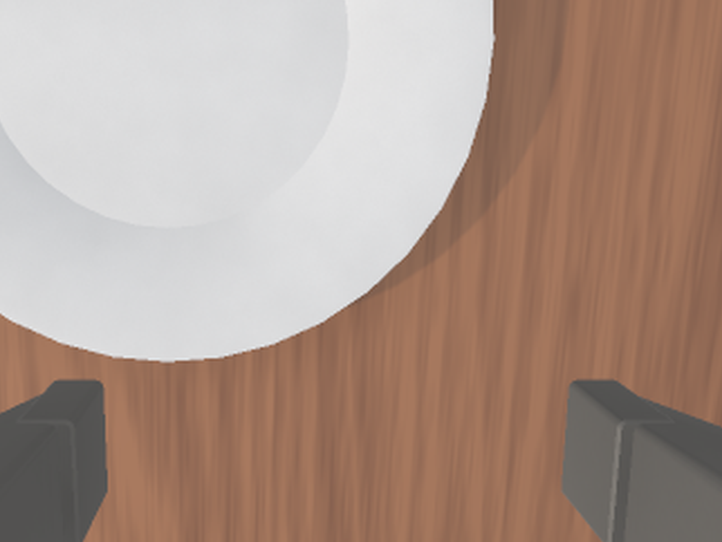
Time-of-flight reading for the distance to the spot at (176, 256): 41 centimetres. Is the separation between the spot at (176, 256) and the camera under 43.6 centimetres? Yep.
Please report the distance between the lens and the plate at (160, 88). It's 40 centimetres away.
